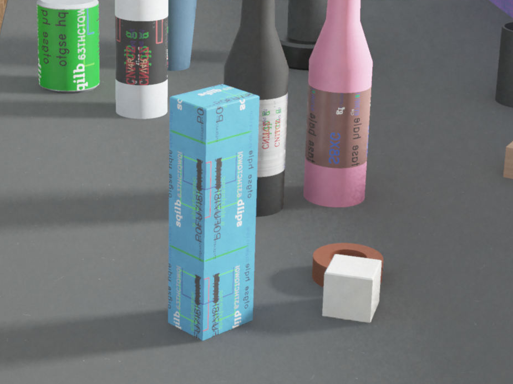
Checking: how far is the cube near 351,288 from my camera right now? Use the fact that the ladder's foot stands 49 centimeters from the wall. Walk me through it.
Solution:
Actual size ~ 4.5 cm
Edges: (324, 284), (379, 292)
Size in the image = sqrt((379 - 324)**2 + (292 - 284)**2) = 56 px
Focal length ~ 1310 px
Distance = focal length * actual size / size in the image = 1310 * 4.5 / 56 = 105.3 cm
